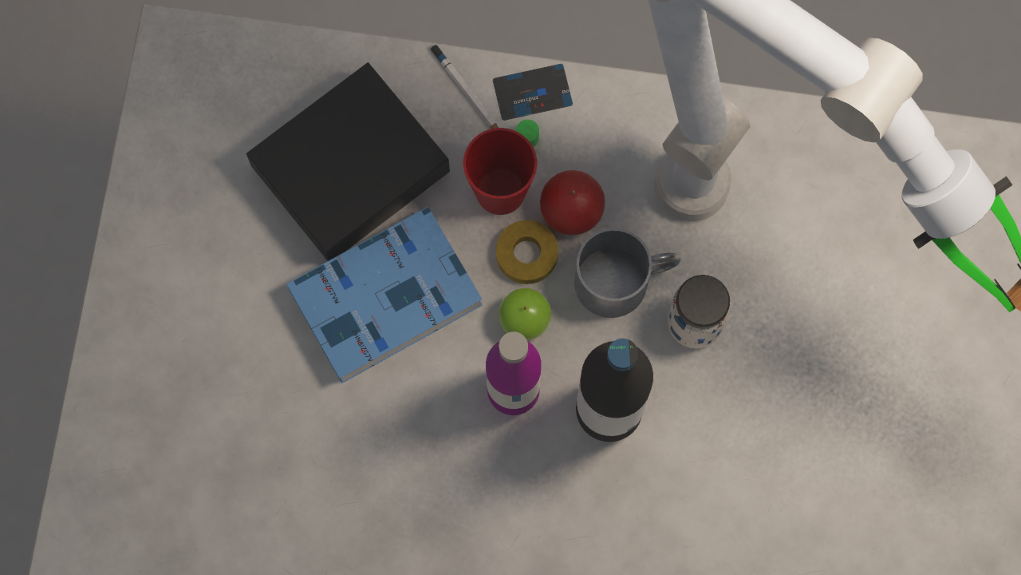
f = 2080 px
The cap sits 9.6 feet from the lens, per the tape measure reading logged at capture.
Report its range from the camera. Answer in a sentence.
It's 9.6 feet away.
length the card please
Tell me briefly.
0.3 feet end to end.
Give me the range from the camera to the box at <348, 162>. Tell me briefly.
9.5 feet from the camera.
